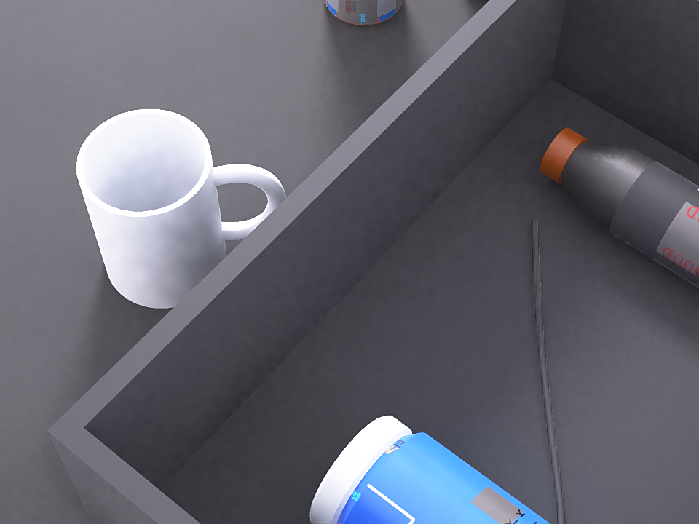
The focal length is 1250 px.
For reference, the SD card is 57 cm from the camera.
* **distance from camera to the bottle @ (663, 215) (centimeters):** 68
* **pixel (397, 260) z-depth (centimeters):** 71
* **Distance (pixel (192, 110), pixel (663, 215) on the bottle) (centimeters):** 29
